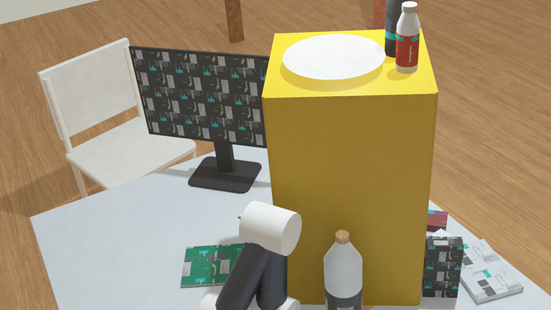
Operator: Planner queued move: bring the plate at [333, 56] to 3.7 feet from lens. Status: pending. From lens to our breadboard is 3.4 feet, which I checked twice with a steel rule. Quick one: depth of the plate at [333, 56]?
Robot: 4.4 feet
